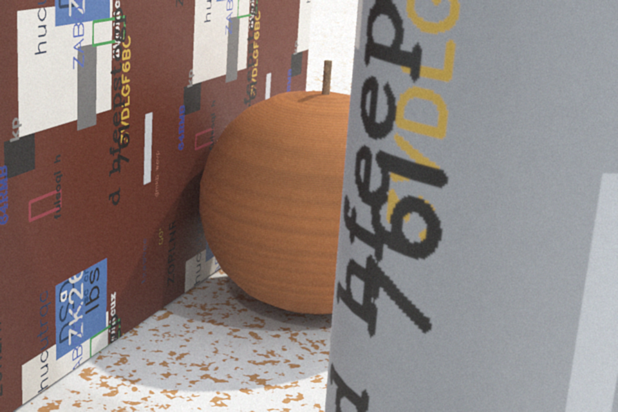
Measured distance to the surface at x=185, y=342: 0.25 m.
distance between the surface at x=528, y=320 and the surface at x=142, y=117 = 0.144 m
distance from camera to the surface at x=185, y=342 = 0.25 m
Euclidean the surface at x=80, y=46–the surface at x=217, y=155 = 0.056 m
